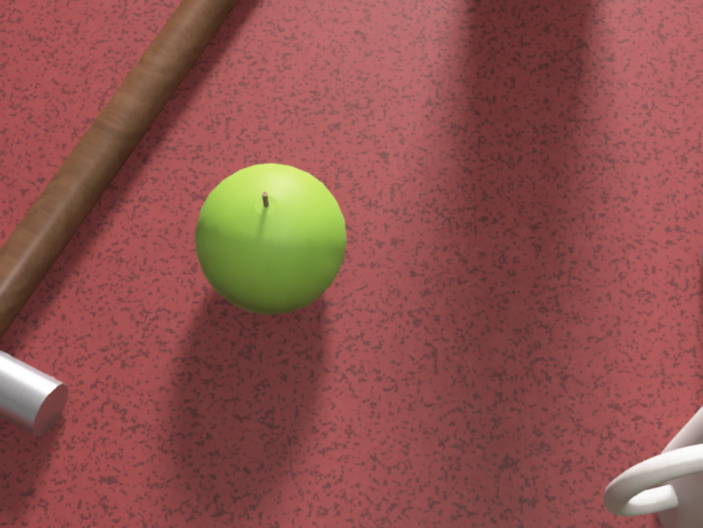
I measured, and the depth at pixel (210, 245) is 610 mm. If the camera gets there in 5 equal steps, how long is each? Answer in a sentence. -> That comes to 122 mm.
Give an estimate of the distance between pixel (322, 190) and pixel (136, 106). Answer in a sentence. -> I get 153 mm.
